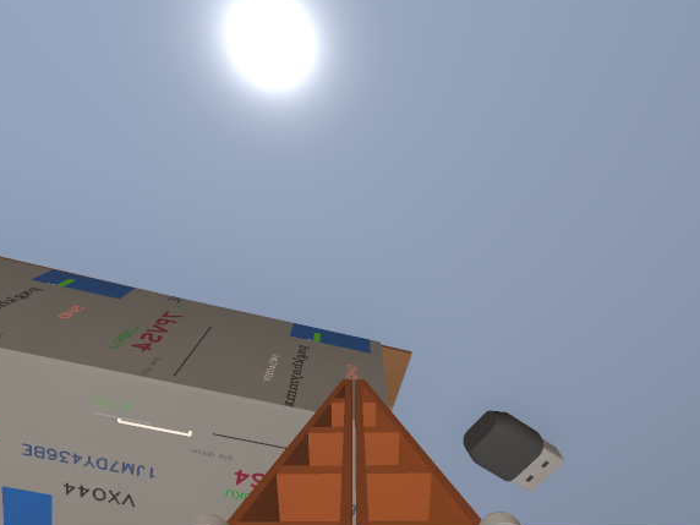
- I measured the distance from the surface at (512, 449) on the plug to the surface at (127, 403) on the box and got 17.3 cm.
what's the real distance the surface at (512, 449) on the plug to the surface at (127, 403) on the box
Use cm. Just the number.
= 17.3
